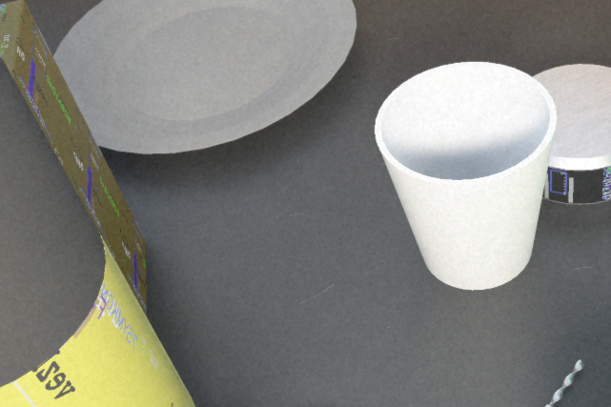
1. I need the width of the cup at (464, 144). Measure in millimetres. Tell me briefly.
Somewhere near 77 millimetres.
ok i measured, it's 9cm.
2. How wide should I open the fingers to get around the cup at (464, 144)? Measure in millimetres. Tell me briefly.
You said it's 90 millimetres.
